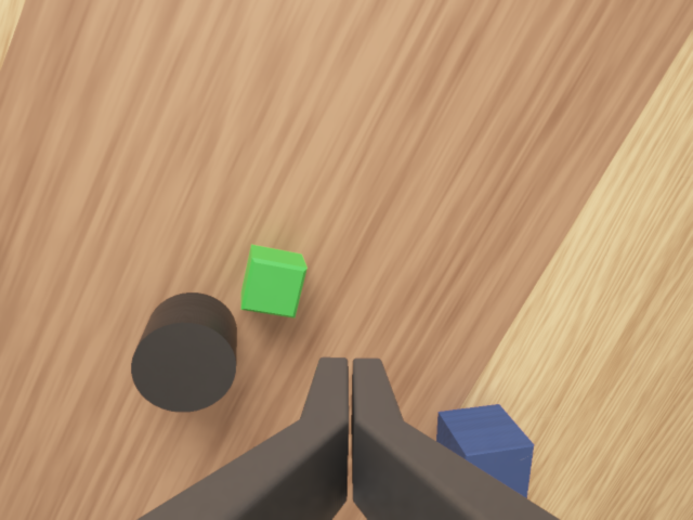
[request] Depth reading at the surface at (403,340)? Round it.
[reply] 25 centimetres.
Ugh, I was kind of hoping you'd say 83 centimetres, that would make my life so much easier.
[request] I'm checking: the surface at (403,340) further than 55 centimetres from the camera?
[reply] No.
